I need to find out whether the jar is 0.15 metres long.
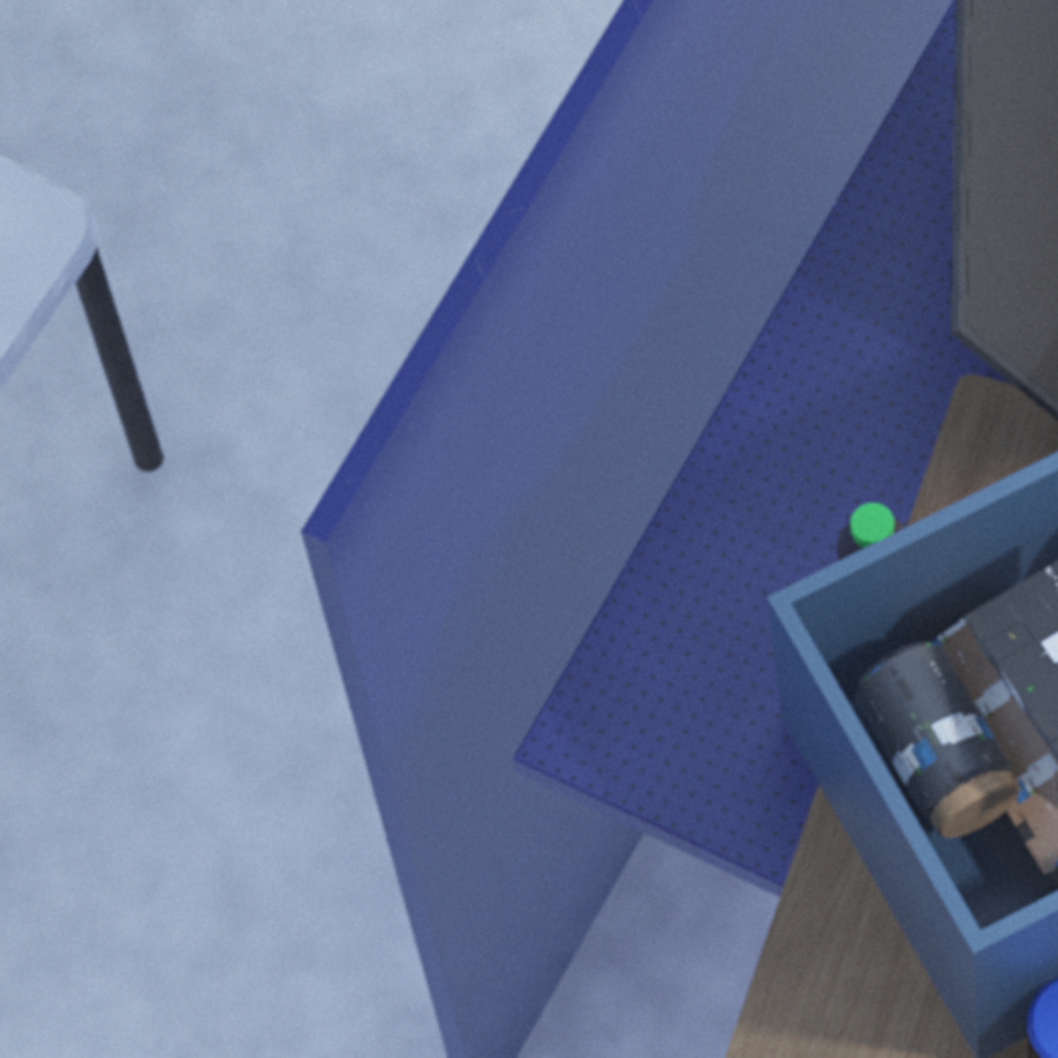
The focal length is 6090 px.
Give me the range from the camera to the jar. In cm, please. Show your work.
True span ≈ 13.7 cm
Edges: (888, 654), (986, 823)
Span in pixels = √((986 - 888)² + (823 - 654)²) = 195 px
Depth = focal length × true span / span in pixels = 6090 × 13.7 / 195 = 427.9 cm
